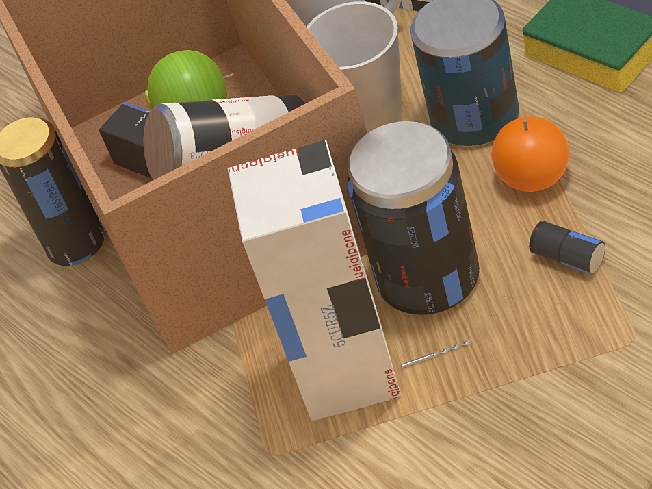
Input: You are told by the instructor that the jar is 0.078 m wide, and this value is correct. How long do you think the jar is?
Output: It's 0.152 m long.
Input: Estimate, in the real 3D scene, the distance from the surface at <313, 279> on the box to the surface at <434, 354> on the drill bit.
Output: It comes to 0.169 m.
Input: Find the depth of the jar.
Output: The depth is 1.052 m.
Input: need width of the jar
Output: 0.078 m
